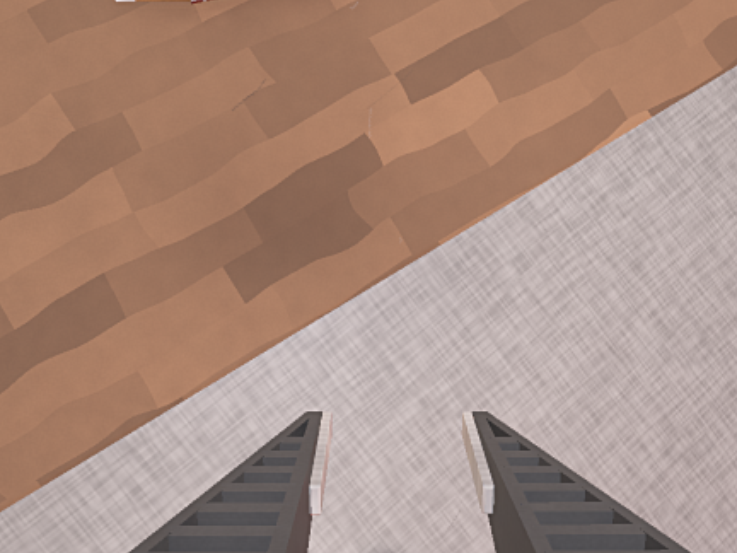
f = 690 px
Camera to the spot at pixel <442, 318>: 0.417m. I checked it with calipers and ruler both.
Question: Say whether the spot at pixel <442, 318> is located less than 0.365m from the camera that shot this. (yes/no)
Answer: no

